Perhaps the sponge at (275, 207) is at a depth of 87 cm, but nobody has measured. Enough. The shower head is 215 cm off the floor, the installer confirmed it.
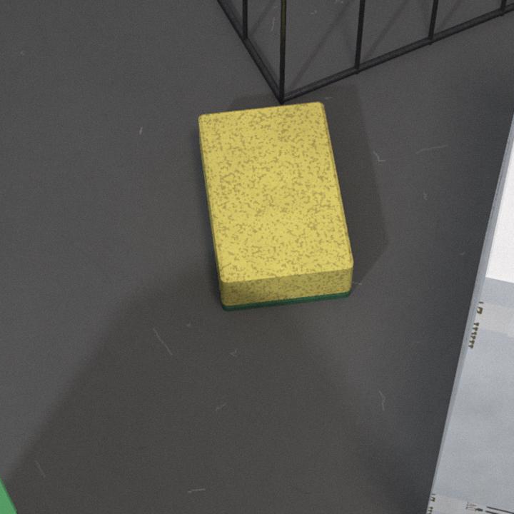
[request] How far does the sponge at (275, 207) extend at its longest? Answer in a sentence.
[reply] The overall length of the sponge at (275, 207) works out to 12 cm.
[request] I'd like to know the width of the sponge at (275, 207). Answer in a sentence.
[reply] The true width of the sponge at (275, 207) is 7 cm.
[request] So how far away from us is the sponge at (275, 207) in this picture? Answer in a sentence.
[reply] Measured from the camera, the sponge at (275, 207) is 92 cm away.
